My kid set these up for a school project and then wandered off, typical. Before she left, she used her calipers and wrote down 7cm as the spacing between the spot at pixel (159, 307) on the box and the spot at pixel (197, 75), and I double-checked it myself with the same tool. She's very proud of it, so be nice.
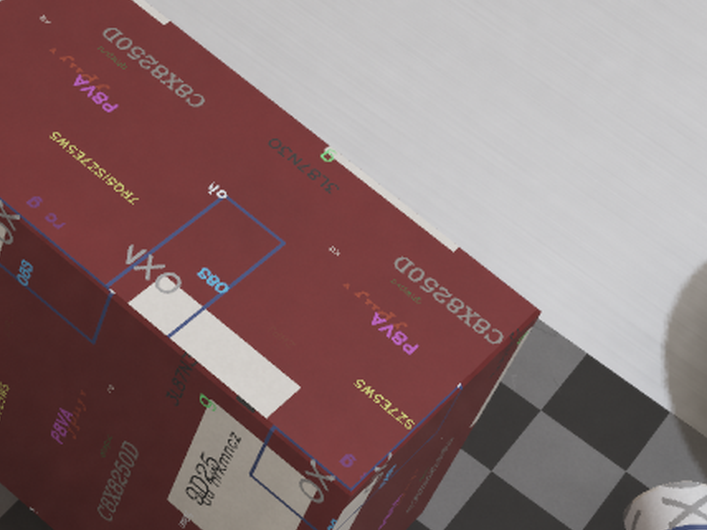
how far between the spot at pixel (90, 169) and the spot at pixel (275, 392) About 7cm
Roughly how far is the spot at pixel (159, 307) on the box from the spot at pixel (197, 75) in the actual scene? 7cm
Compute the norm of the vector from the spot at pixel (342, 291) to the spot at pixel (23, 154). About 7cm
